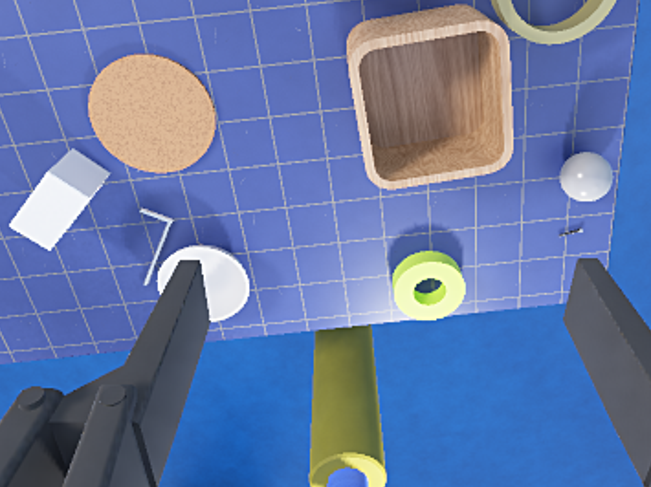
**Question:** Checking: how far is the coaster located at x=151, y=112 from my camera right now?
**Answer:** 18.7 inches

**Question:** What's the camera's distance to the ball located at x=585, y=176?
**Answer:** 18.2 inches

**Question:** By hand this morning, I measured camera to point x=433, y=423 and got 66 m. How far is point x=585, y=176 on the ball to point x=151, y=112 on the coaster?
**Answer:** 14.3 inches

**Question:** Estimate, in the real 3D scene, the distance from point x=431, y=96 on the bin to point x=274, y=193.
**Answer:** 6.4 inches

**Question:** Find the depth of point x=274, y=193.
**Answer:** 20.3 inches

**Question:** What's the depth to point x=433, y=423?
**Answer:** I think there's been a mix-up: it looks like 66.3 inches, not 66 m.

